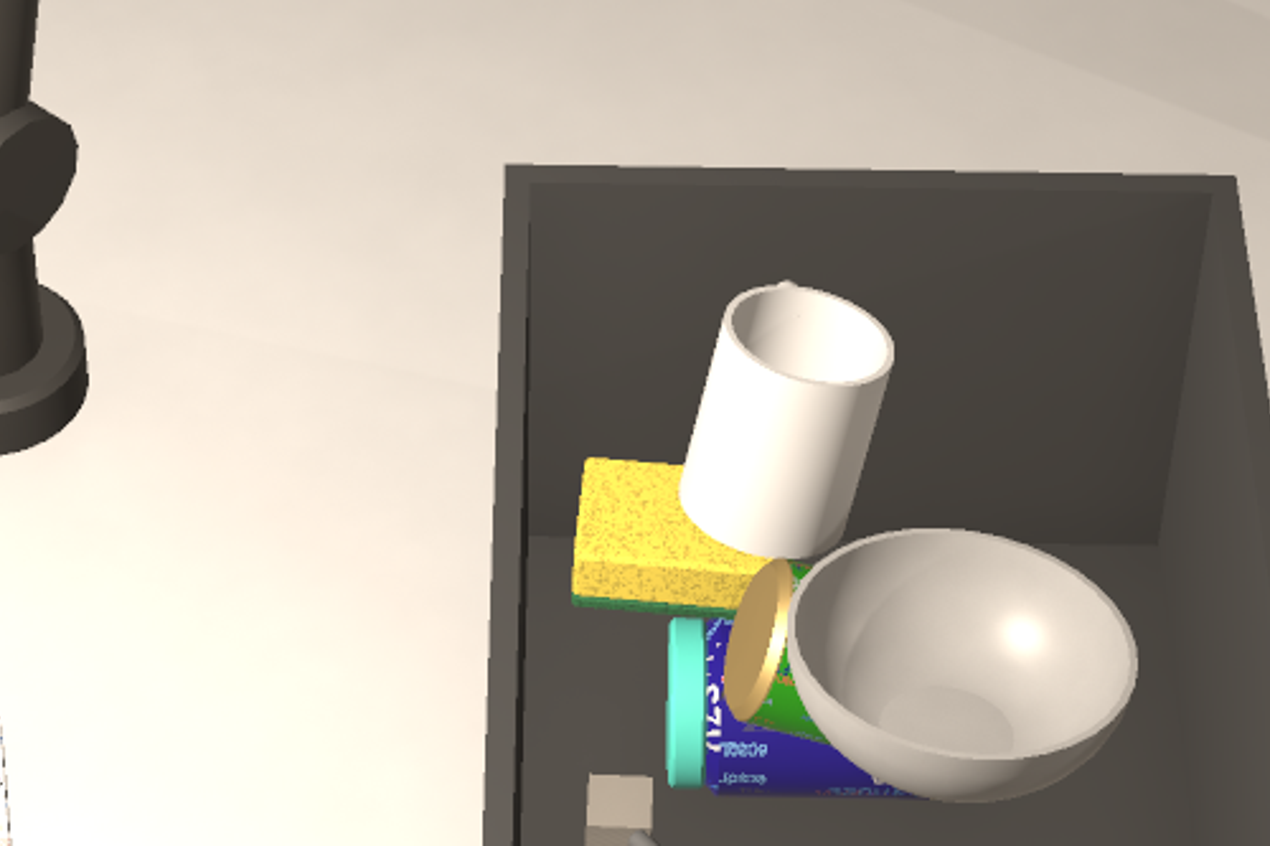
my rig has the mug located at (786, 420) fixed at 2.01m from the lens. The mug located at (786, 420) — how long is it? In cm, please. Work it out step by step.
Depth ~ 201.0 cm (as stated)
Edge pixels: (747, 552), (821, 293)
Size in pixels = sqrt((821 - 747)**2 + (552 - 293)**2) = 269 px
Focal length ~ 4250 px
Actual size = depth * size in pixels / focal length = 201.0 * 269 / 4250 = 12.7 cm
